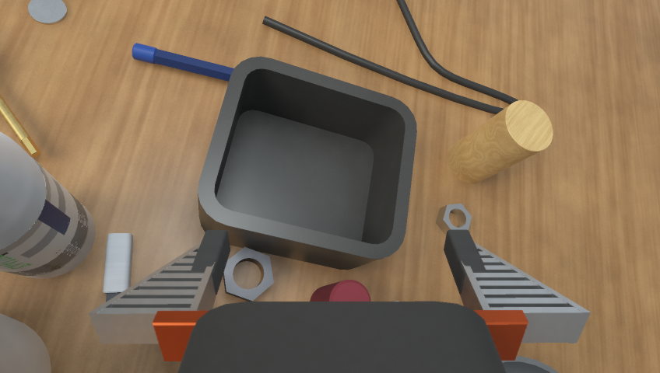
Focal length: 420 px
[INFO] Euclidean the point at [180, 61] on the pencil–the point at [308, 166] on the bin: 0.1 meters
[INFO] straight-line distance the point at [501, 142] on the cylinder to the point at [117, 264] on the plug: 0.22 meters
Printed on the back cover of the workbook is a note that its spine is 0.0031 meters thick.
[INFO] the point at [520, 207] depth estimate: 0.31 meters
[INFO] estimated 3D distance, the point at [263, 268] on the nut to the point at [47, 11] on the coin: 0.2 meters
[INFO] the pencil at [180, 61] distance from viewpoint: 0.26 meters
